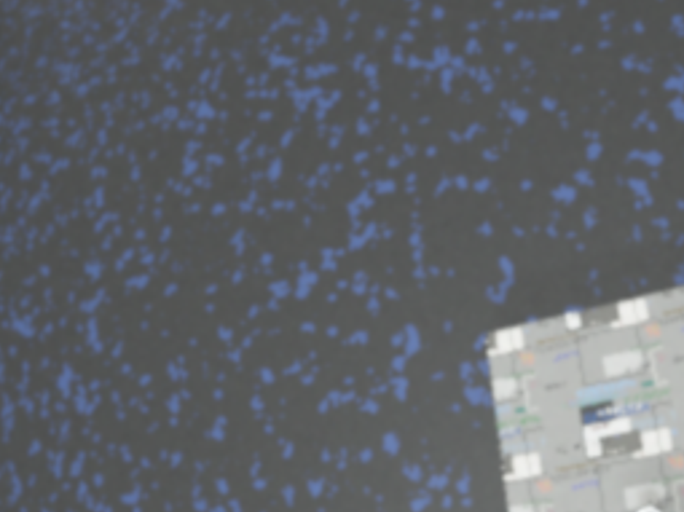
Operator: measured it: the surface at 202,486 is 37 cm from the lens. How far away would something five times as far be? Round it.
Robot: That comes to 185 cm.
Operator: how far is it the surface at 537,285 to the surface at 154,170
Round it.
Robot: The distance from the surface at 537,285 to the surface at 154,170 is 27 cm.
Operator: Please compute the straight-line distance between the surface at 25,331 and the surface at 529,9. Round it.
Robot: As the crow flies, the surface at 25,331 to the surface at 529,9 is 39 cm.
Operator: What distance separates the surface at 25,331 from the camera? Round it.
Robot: The distance from the camera to the surface at 25,331 is 50 cm.
